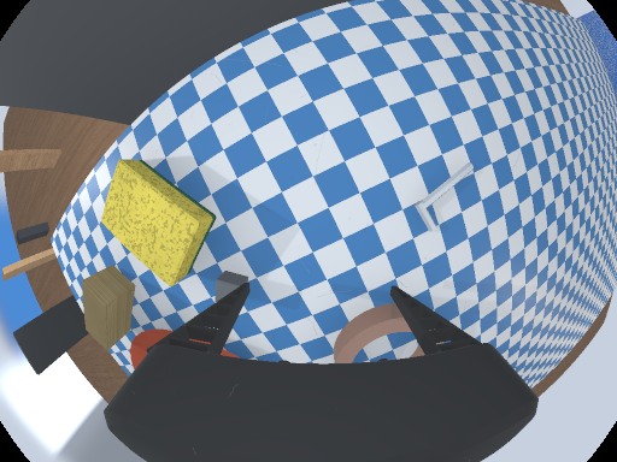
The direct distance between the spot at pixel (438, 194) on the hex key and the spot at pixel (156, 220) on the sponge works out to 22.1 centimeters.
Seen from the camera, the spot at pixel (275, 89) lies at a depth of 15.2 centimeters.
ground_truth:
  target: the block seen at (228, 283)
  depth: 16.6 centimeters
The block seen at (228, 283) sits 16.6 centimeters from the camera.
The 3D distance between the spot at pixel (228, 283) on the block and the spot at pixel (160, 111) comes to 17 centimeters.
